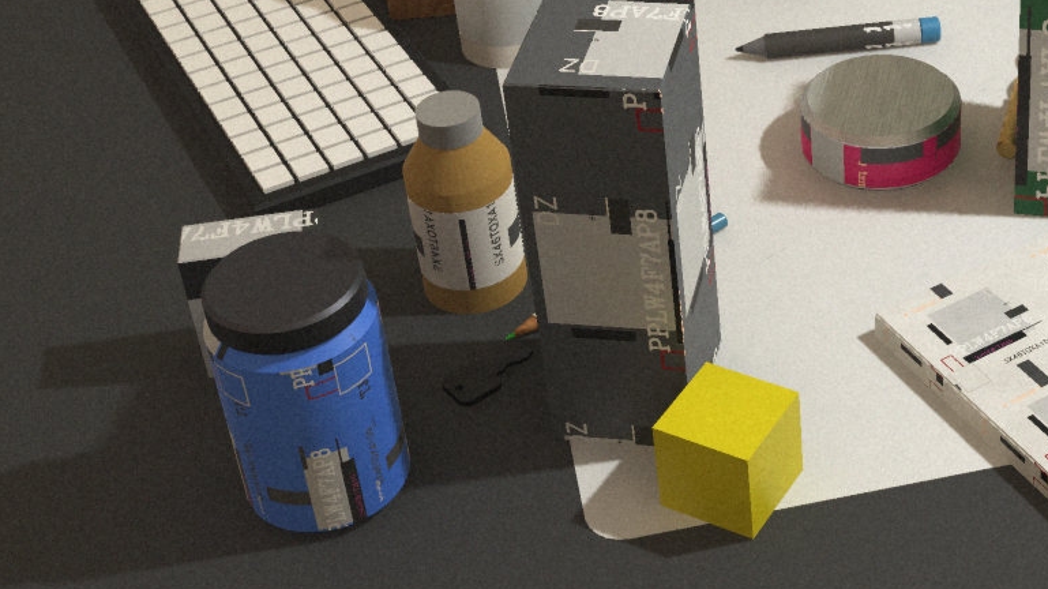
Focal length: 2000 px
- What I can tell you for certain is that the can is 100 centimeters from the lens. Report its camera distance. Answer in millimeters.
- 1000 mm
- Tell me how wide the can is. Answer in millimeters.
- approx. 80 mm
